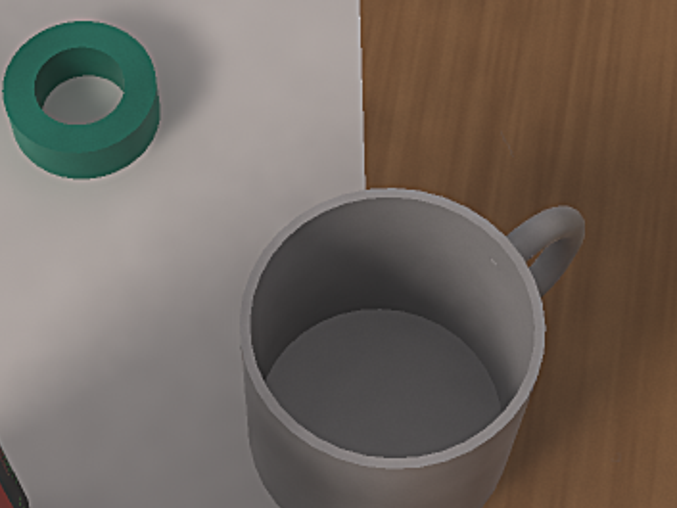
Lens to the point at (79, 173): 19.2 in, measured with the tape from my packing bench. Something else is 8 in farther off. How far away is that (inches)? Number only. 27.2
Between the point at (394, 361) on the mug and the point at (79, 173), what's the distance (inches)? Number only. 4.3
